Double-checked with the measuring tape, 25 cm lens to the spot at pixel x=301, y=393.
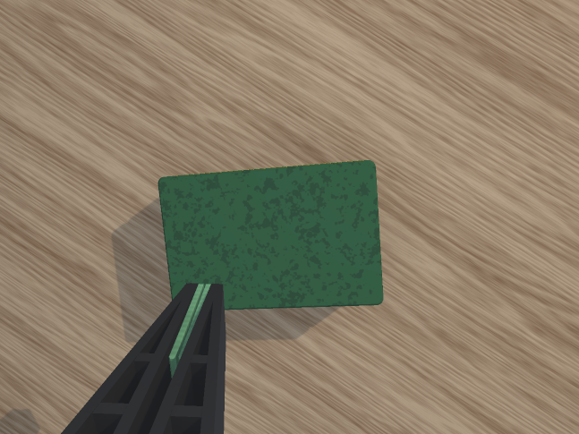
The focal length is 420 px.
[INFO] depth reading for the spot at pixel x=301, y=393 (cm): 25
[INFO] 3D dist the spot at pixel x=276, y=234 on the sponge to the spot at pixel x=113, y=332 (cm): 14
